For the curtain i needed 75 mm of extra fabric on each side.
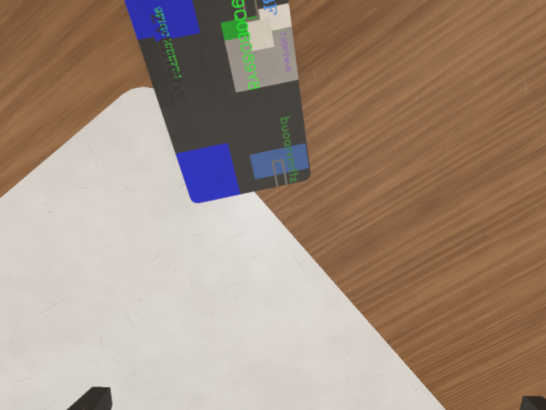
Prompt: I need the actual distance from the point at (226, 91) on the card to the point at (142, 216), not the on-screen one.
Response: Around 67 mm

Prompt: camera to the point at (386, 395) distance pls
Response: Around 260 mm

